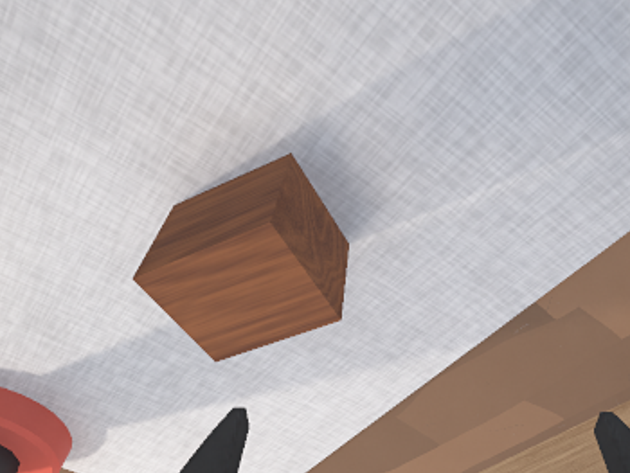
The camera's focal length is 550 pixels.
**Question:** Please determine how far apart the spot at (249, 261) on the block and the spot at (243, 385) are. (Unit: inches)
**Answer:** 5.5

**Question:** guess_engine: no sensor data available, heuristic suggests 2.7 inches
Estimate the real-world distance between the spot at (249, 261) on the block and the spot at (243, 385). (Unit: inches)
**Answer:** 5.5

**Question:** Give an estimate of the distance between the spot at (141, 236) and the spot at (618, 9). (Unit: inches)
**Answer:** 8.1

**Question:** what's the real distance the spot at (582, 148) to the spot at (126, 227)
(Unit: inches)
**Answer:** 7.6

